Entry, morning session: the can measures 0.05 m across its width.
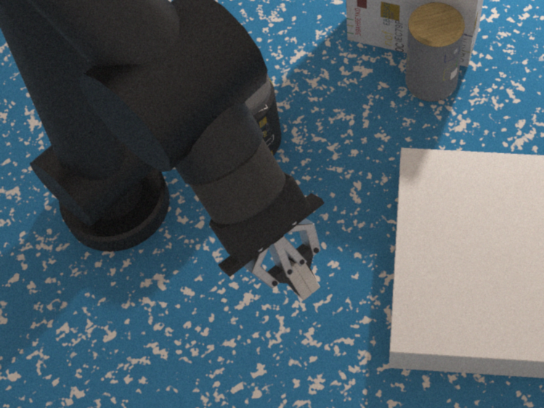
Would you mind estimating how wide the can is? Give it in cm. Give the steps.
Actual size = 5.0 cm, as given
There's nothing to calculate: the width is 5.0 cm.
